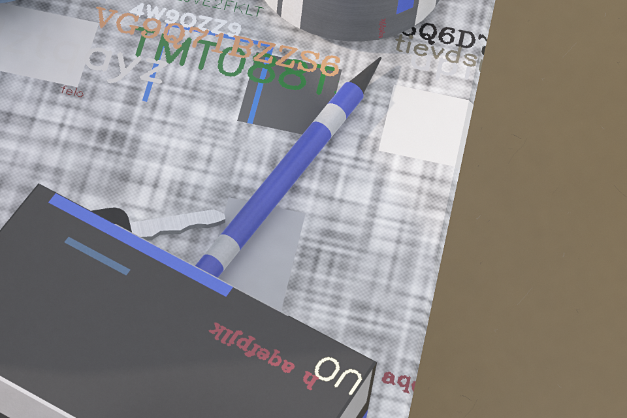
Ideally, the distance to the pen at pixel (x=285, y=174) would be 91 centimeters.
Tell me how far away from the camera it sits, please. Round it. 82 centimeters
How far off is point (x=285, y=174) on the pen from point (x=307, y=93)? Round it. 4 centimeters
